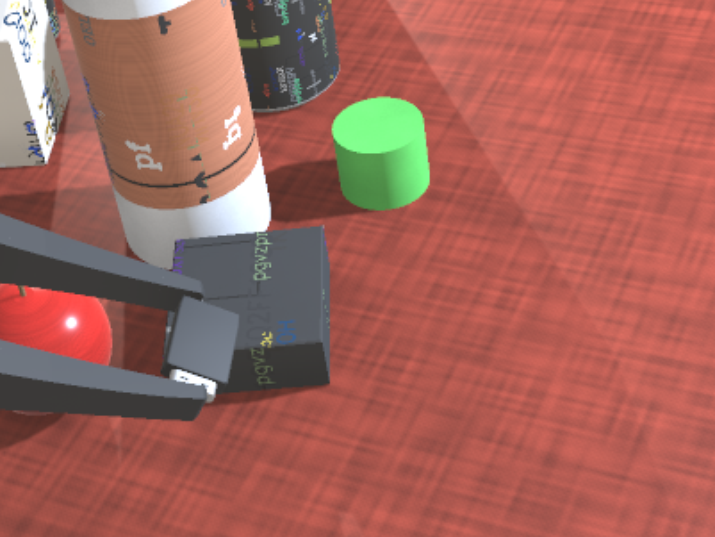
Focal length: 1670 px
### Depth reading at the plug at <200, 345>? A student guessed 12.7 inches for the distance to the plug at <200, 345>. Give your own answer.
24.9 inches or so.

